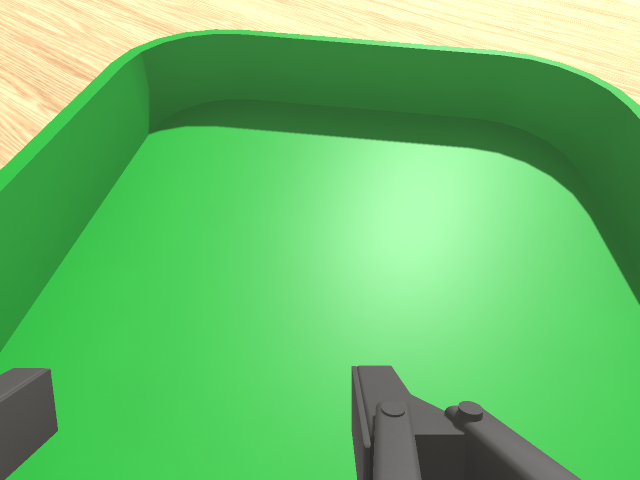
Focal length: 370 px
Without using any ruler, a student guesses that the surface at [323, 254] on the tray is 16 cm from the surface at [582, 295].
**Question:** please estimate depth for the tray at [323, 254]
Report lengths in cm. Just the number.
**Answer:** 17.6

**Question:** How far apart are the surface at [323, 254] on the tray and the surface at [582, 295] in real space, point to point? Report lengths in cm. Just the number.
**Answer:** 11.8

